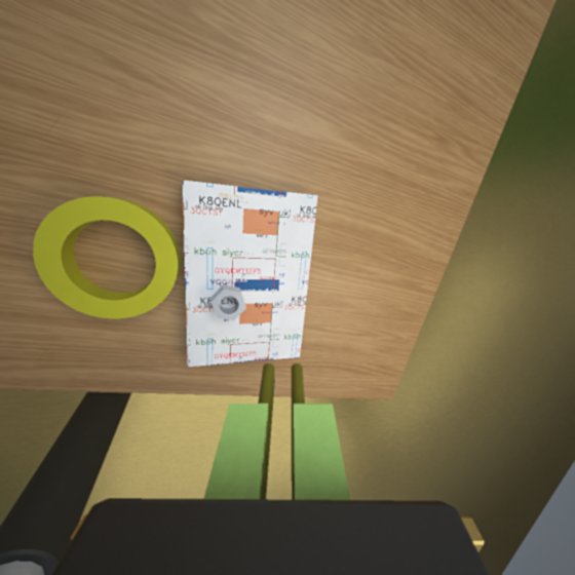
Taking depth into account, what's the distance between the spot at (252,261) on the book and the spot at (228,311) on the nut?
About 6 centimeters
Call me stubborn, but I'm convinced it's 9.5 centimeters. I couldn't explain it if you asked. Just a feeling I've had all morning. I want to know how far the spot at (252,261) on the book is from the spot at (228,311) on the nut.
About 6 centimeters
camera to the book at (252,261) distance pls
About 27.9 centimeters
